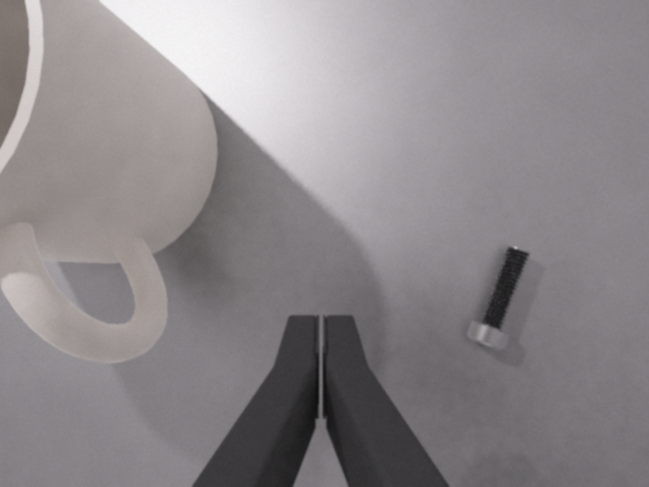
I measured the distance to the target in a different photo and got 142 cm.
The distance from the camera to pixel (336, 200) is 20 cm.
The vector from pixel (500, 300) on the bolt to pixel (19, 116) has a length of 14 cm.
